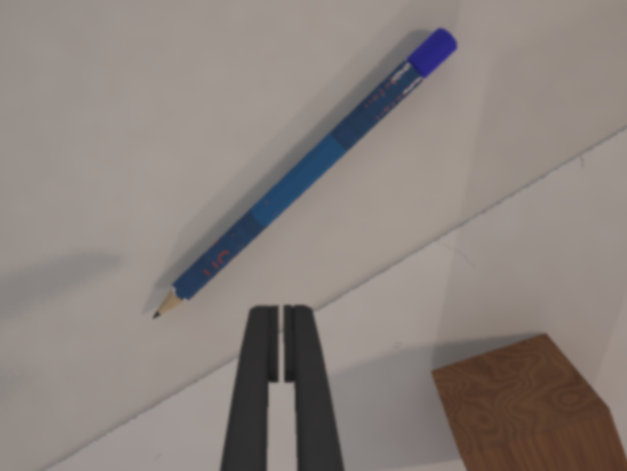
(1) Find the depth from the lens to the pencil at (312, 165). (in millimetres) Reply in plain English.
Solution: Measured from the camera, the pencil at (312, 165) is 162 mm away.
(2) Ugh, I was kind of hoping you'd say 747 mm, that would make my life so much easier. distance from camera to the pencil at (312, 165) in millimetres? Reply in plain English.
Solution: In camera coordinates, the pencil at (312, 165) has a depth of 162 mm.
